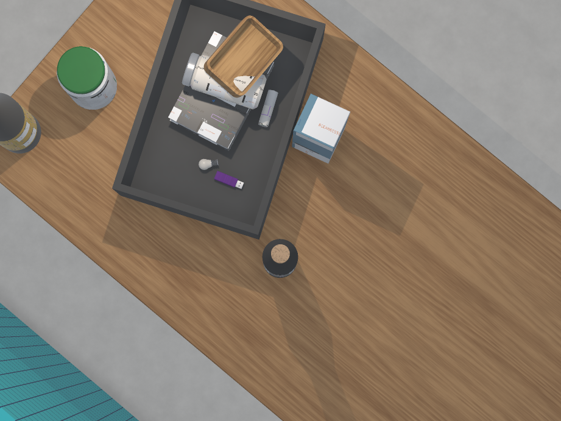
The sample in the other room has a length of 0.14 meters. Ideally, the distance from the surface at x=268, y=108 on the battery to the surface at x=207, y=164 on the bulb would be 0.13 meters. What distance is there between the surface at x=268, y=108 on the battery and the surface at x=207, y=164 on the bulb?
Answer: 0.15 meters.
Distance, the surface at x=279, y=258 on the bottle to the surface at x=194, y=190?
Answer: 0.3 meters.
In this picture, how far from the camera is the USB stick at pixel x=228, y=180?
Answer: 2.26 meters.
